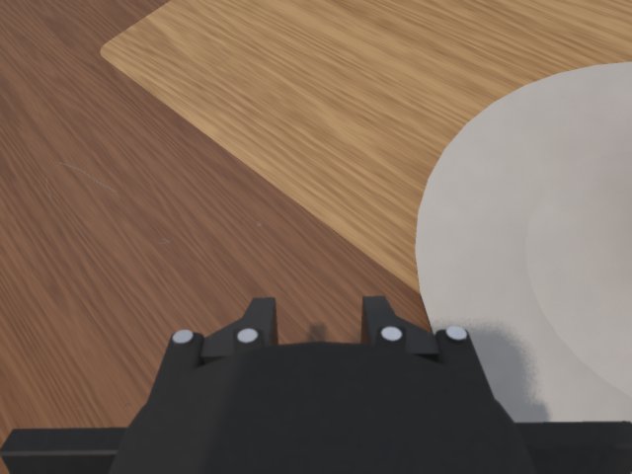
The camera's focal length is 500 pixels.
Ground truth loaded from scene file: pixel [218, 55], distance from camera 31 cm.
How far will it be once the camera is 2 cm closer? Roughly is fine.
29 cm

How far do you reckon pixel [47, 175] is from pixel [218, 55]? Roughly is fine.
12 cm

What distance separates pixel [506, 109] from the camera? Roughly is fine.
24 cm

